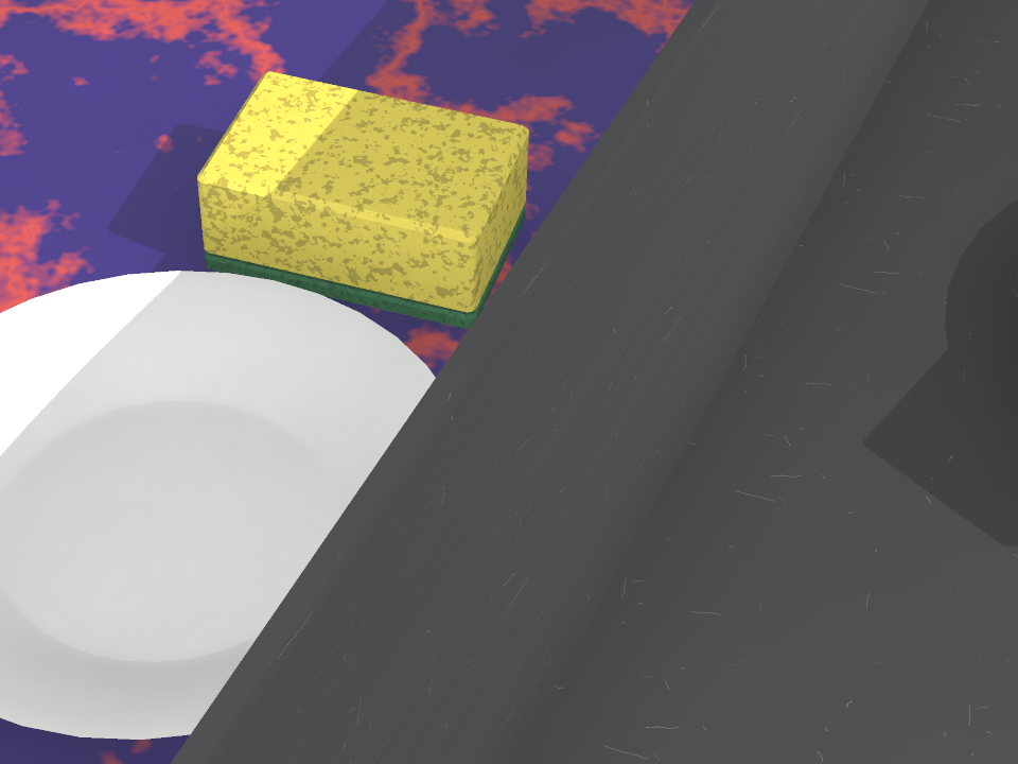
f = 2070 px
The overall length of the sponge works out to 0.1 m.
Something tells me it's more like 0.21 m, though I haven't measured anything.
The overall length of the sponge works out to 0.1 m.
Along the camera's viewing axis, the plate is 0.58 m out.
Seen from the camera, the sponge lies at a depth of 0.61 m.
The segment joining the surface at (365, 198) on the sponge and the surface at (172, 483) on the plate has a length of 0.1 m.
